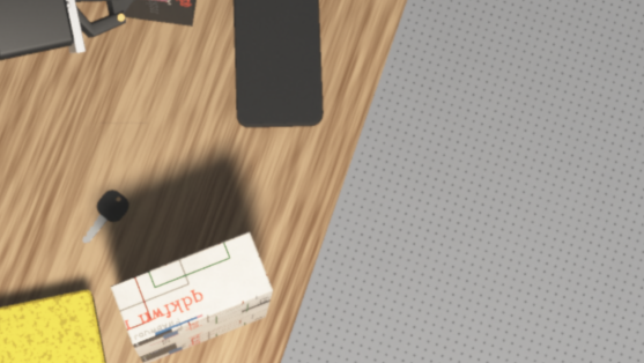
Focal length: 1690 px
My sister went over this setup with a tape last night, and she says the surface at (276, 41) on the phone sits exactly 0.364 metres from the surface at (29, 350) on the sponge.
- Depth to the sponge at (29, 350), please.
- Approximately 1.477 metres.
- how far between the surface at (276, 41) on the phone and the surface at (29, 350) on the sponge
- 0.364 metres.
